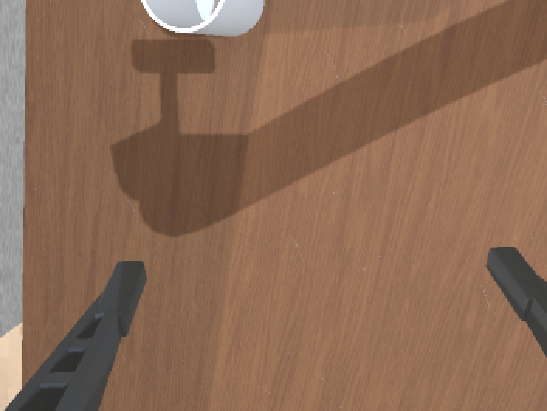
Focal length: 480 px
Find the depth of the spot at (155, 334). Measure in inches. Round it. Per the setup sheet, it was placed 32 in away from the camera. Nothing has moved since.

32 in

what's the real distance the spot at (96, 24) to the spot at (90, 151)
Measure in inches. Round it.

7 in

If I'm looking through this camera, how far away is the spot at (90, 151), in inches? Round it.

29 in

